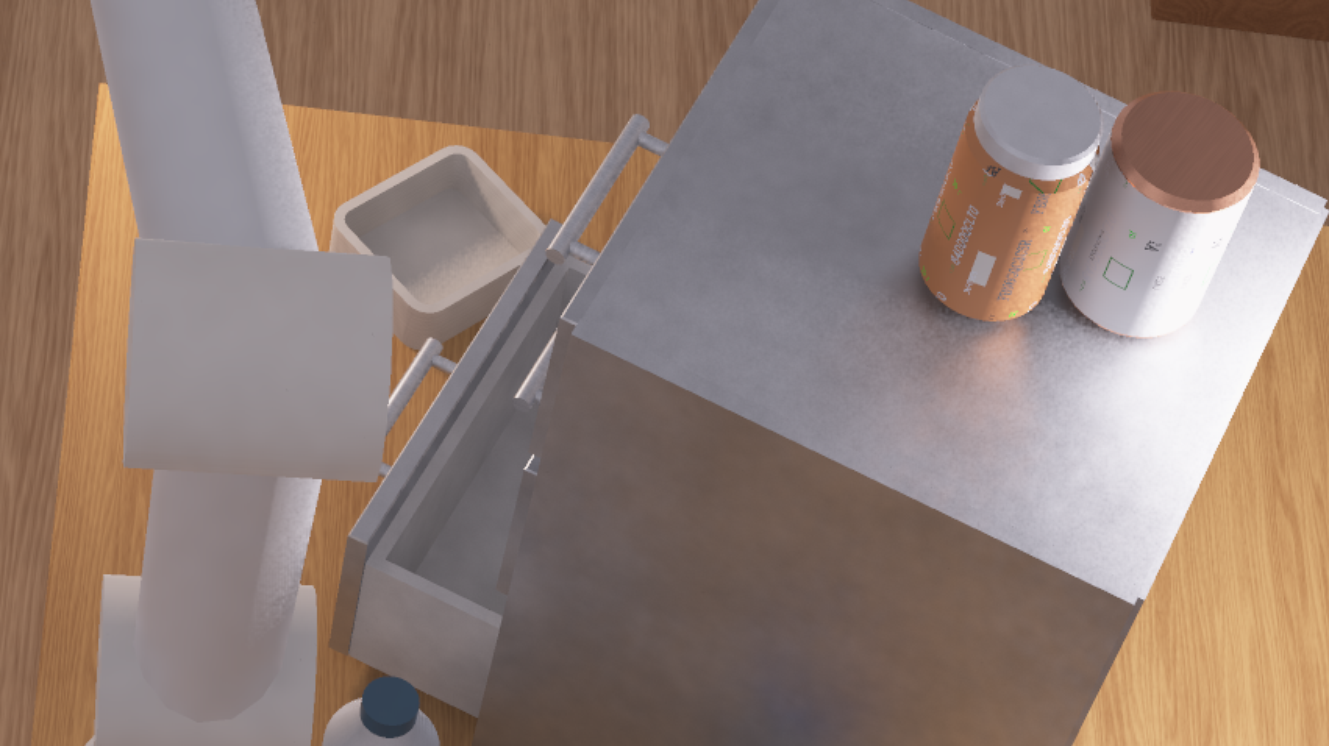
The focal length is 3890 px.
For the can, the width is 7 centimetres.
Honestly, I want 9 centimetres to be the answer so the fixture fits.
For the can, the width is 7 centimetres.
